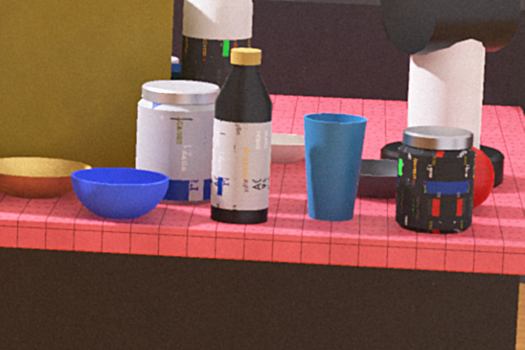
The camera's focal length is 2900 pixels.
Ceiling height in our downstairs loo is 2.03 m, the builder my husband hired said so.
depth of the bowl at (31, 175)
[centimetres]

308

